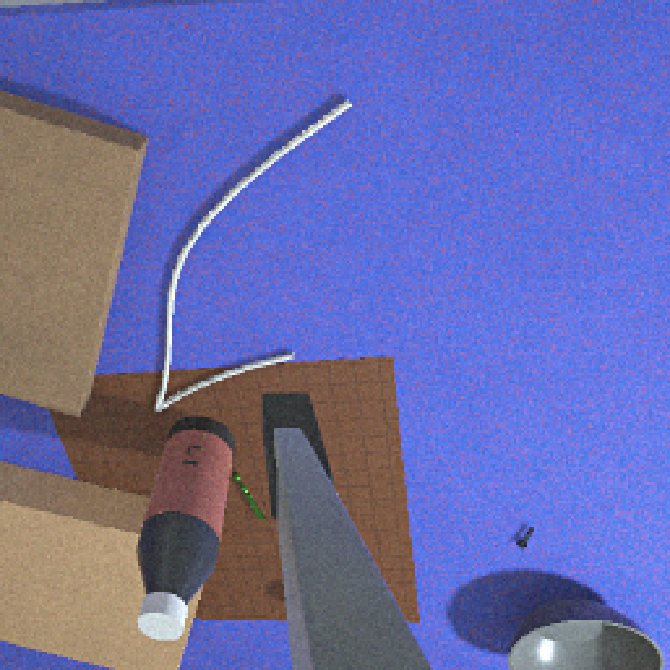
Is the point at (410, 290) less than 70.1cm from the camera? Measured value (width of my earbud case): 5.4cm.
yes
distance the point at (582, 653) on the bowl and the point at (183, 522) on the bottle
It's about 44.1cm.
